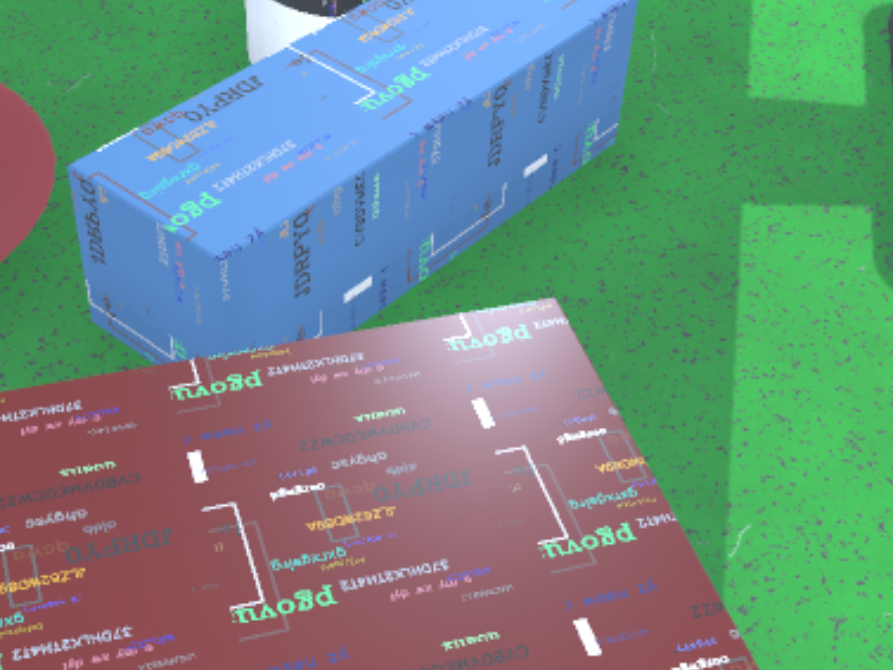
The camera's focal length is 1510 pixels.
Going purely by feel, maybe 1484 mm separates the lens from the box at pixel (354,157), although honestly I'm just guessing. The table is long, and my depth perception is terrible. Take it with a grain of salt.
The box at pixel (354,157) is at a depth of 483 mm.
